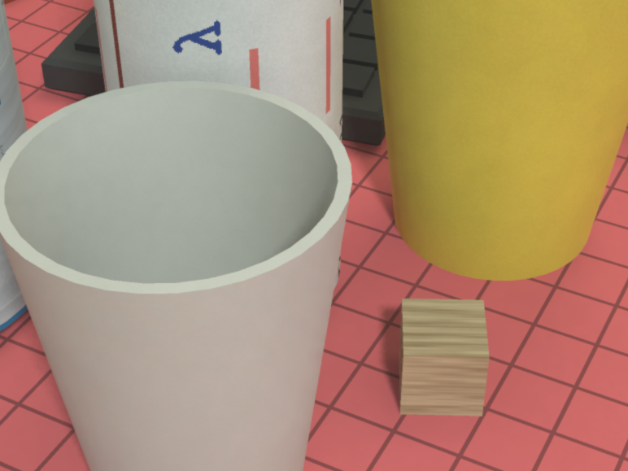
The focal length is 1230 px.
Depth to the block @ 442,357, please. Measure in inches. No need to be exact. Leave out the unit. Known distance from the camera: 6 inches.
6
